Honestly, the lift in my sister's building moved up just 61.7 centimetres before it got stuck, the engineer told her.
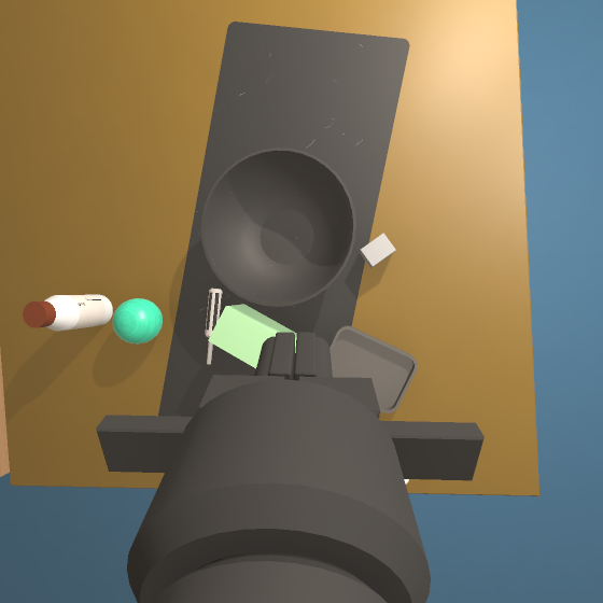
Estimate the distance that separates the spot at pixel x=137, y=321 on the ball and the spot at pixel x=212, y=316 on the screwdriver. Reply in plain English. Approximately 8.9 centimetres.
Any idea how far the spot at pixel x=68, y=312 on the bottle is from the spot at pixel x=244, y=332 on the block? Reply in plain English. Somewhere around 21.7 centimetres.
